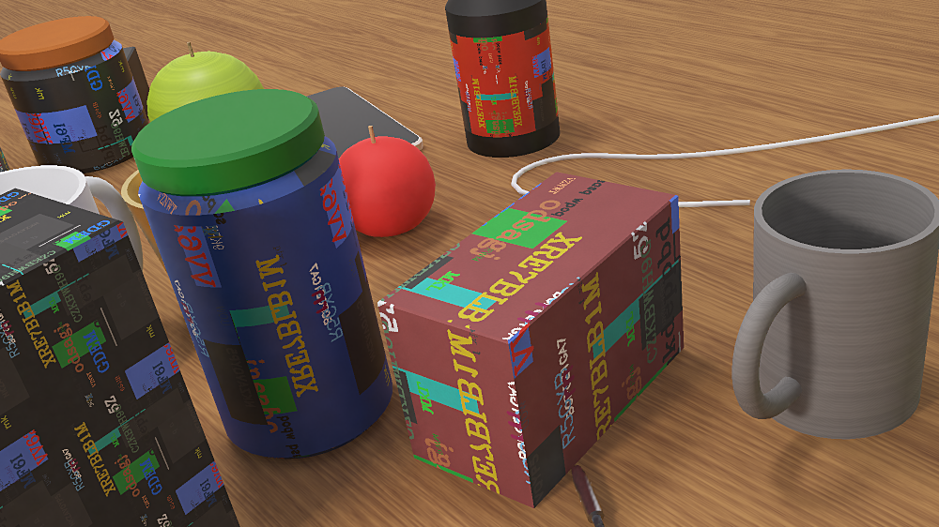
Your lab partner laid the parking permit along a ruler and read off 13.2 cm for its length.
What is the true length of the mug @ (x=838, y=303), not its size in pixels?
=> 11.1 cm.
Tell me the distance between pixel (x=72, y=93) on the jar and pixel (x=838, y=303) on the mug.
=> 58.3 cm.
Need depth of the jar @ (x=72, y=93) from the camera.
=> 72.5 cm.
